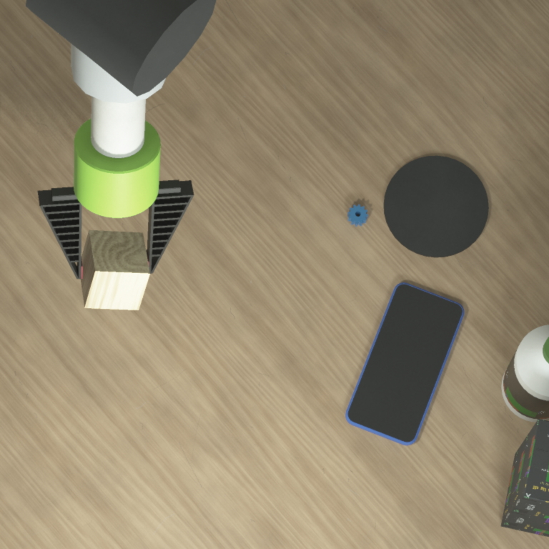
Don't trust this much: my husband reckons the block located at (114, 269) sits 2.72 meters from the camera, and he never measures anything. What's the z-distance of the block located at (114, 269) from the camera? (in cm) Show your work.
Actual size ≈ 5.8 cm
Opposite edges: (83, 268), (149, 271)
Size in the image = sqrt((149 - 83)^2 + (271 - 268)^2) = 66 px
Focal length ≈ 2290 px
Distance = focal length * actual size / size in the image = 2290 * 5.8 / 66 = 201.2 cm
